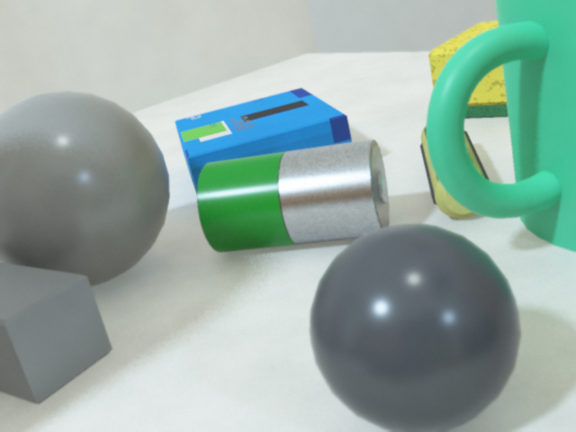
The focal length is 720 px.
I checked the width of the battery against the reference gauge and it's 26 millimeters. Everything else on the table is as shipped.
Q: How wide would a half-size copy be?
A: 13 millimeters
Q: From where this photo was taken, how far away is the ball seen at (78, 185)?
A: 187 millimeters
